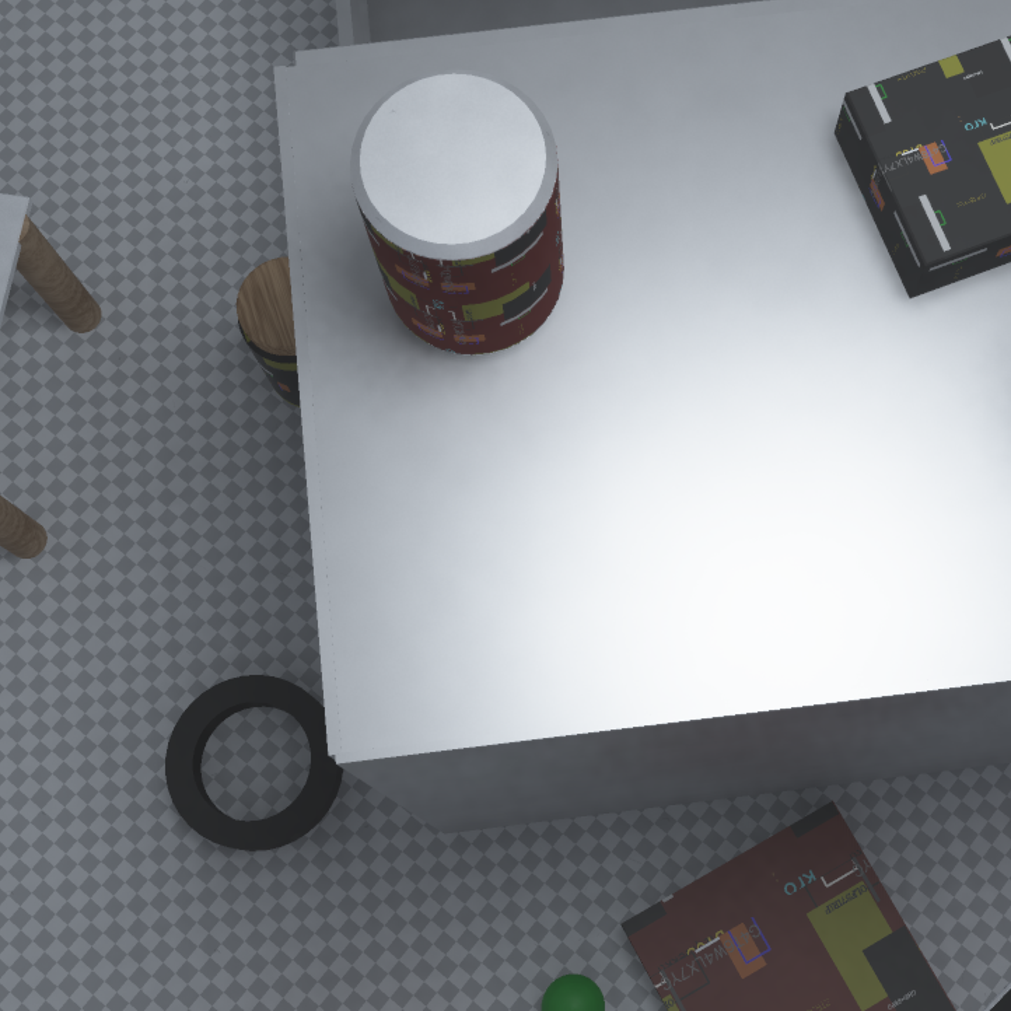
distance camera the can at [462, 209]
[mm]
596 millimeters
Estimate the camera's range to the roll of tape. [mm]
1093 millimeters
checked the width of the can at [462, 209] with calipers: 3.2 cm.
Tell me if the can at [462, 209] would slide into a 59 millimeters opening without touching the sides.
yes
